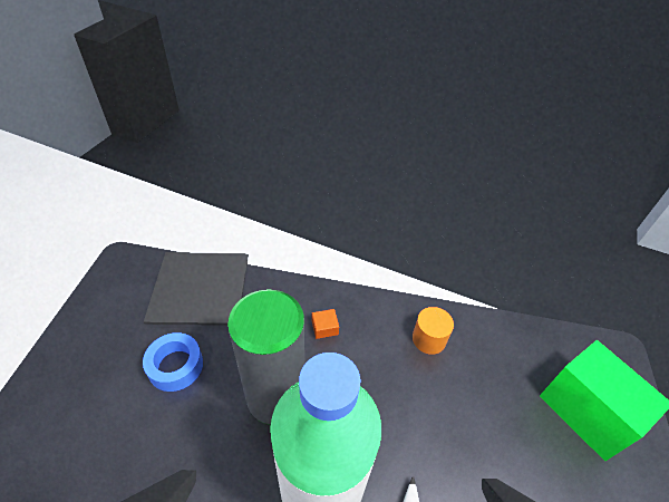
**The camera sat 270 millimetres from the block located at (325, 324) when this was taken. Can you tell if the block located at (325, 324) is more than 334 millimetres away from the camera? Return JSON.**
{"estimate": false}

